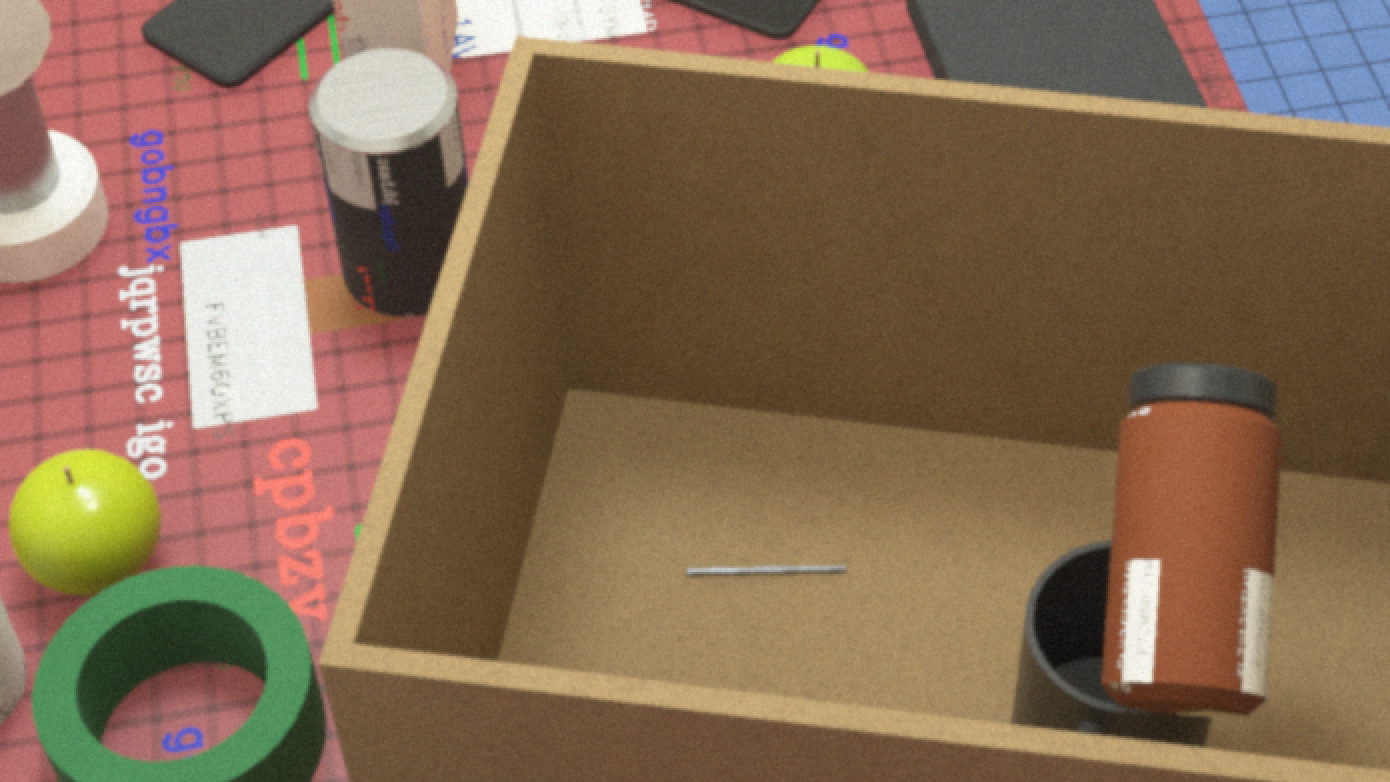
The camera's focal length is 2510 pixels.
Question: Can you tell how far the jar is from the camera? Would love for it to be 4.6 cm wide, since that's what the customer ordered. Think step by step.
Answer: True size ≈ 6.1 cm
Edge pixels: (1112, 533), (1275, 545)
Apparent size = √((1275 - 1112)² + (545 - 533)²) = 163 px
Depth = focal length · true size / apparent size = 2510 · 6.1 / 163 = 93.9 cm
